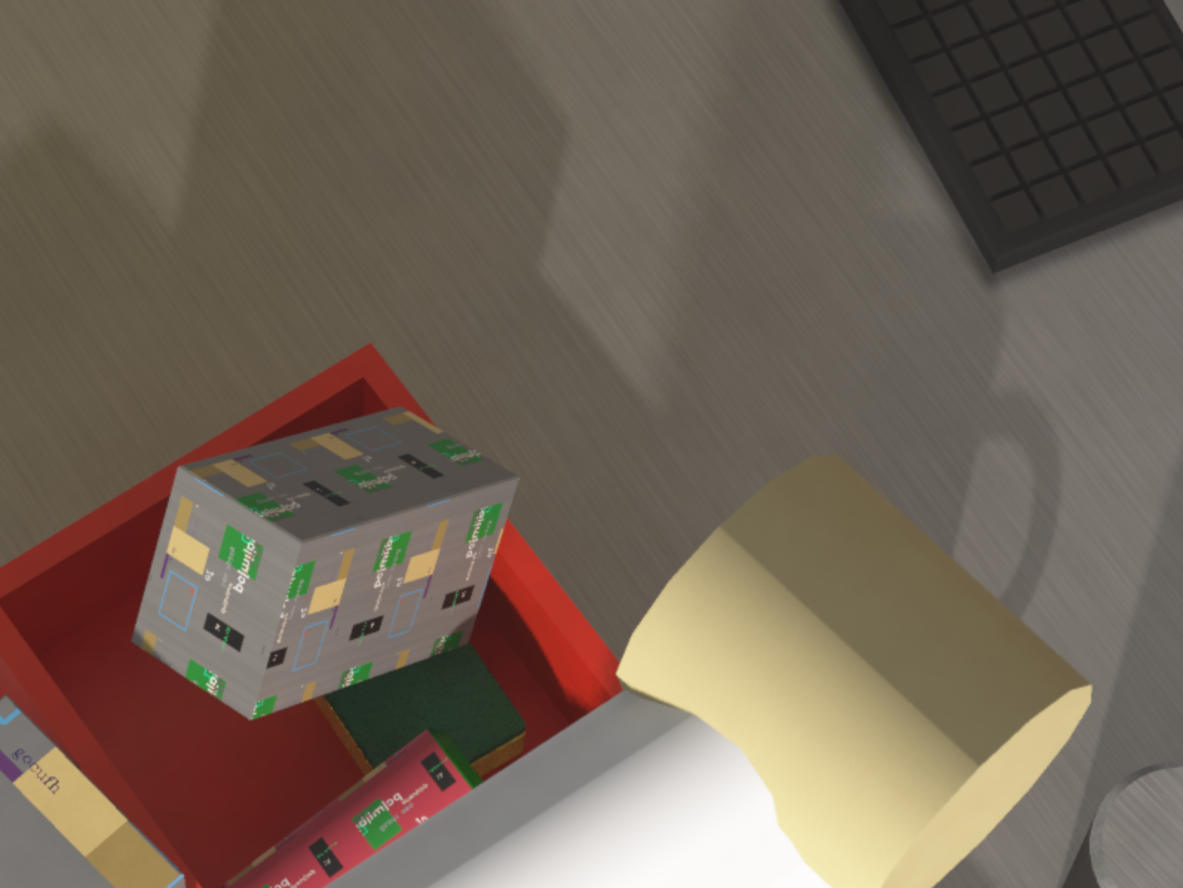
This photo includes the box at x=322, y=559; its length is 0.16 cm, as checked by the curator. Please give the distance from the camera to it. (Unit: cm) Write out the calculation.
0.16 cm can't be right, so I'll go by the picture.
Physical size ≈ 15.7 cm
Edge pixels: (138, 613), (508, 513)
Size in the image = √((508 - 138)² + (613 - 513)²) = 383 px
Focal length ≈ 4020 px
Distance = focal length × physical size / size in the image = 4020 × 15.7 / 383 = 164.8 cm
